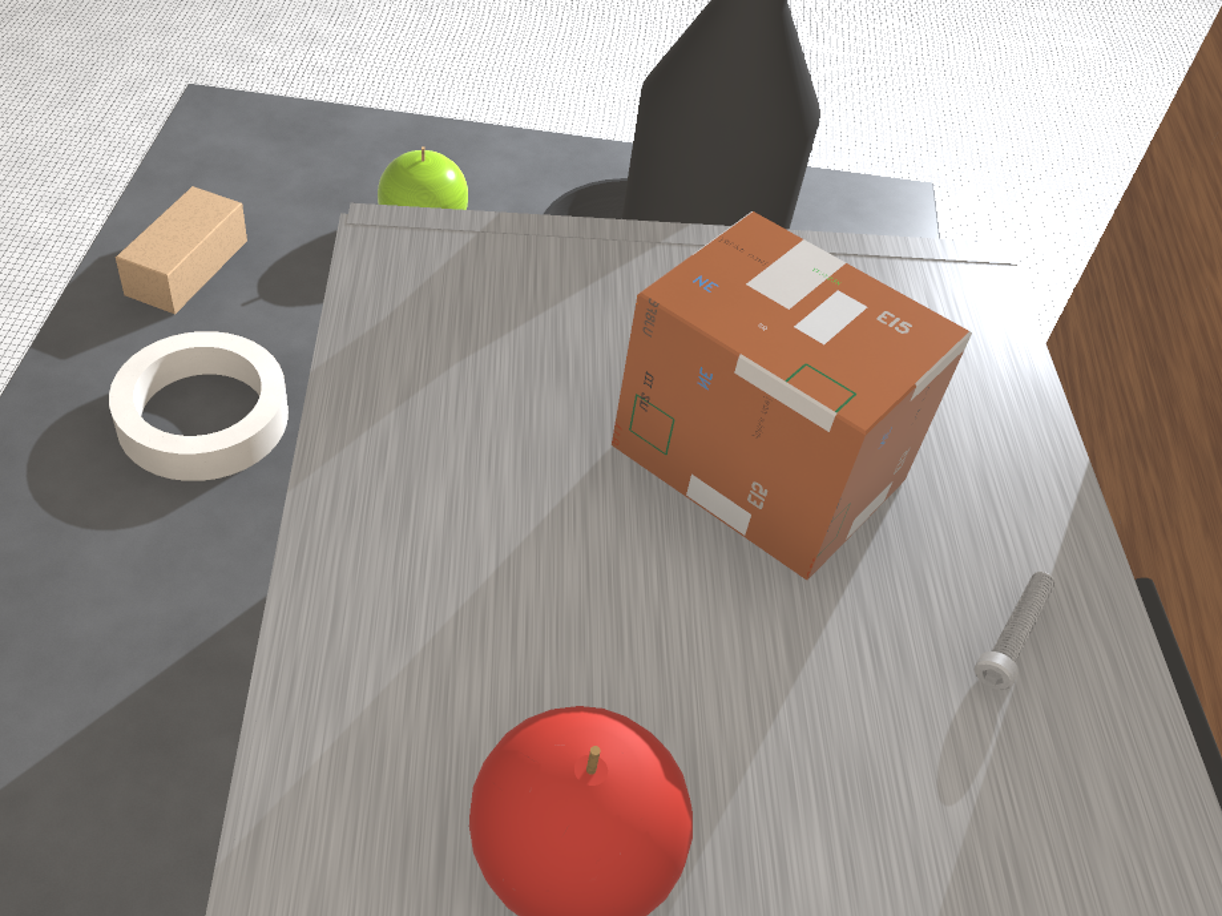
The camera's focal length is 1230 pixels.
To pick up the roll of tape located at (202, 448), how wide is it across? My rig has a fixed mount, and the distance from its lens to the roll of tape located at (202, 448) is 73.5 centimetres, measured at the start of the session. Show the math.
Distance ≈ 73.5 cm (your figure)
Opposite edges: (116, 426), (283, 385)
Span in the image = sqrt((283 - 116)^2 + (426 - 385)^2) = 172 px
Physical span = distance * span in the image / focal length = 73.5 * 172 / 1230 = 10.3 cm
